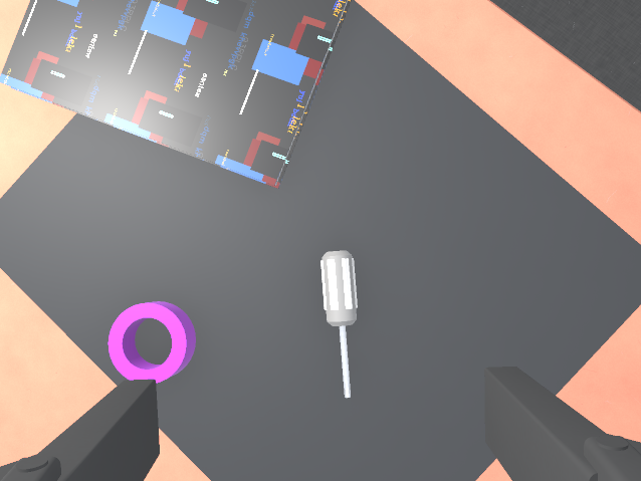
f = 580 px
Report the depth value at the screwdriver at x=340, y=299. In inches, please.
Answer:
13.7in
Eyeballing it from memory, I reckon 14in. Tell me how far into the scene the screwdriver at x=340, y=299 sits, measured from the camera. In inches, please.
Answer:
13.7in
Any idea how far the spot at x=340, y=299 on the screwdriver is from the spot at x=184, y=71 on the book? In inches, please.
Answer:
7in
